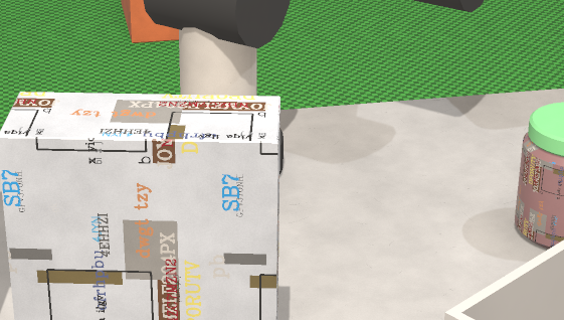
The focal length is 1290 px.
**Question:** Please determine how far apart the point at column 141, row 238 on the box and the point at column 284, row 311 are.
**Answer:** They're about 7.8 inches apart.

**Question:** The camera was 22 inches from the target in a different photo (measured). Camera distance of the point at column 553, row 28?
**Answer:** Estimated at 142.3 inches.

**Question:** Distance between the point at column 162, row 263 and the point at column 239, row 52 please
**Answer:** It's about 12.5 inches.

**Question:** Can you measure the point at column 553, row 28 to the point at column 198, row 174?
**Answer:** They're about 119.4 inches apart.

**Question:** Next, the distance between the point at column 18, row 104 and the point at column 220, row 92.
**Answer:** Approximately 12 inches.

